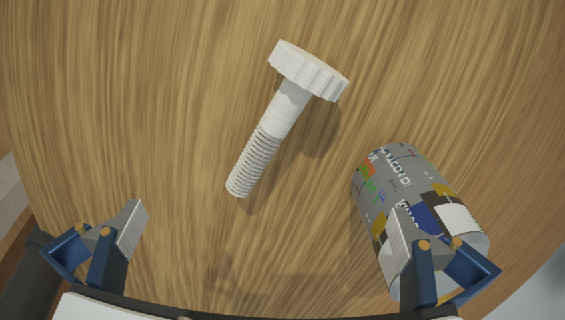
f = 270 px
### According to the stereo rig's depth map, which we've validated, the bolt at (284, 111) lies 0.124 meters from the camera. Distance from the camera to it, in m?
0.124

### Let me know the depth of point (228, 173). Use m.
0.174

